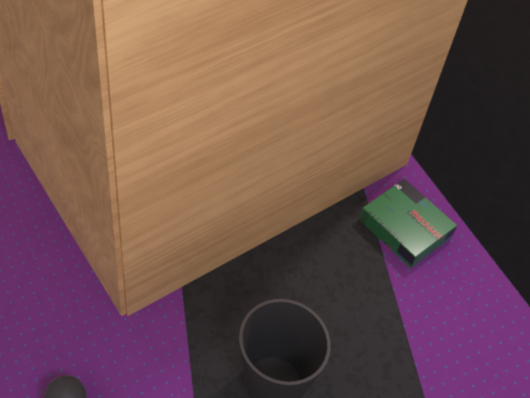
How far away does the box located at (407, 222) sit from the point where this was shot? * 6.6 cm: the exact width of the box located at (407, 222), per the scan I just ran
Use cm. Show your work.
Actual size ≈ 6.6 cm (your figure)
Endpoints: (380, 195), (435, 248)
Apparent size = √((435 - 380)² + (248 - 195)²) = 76 px
Focal length ≈ 830 px
Depth = focal length × actual size / apparent size = 830 × 6.6 / 76 = 72.1 cm
